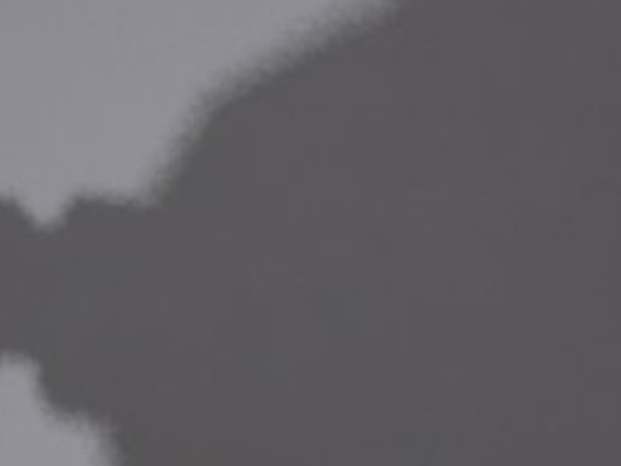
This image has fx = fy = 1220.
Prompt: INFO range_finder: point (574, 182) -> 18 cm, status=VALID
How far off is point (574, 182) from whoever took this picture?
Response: The camera is 18 cm from point (574, 182).

